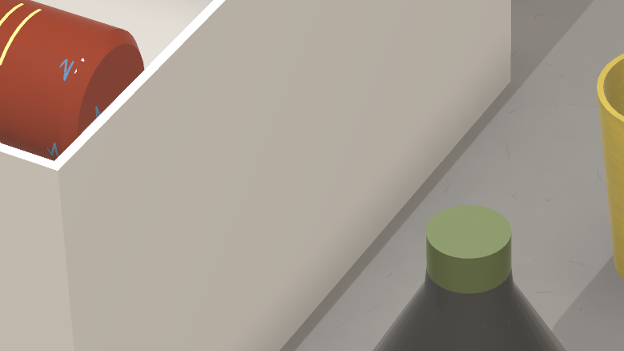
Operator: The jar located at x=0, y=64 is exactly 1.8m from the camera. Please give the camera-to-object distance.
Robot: 1.8m
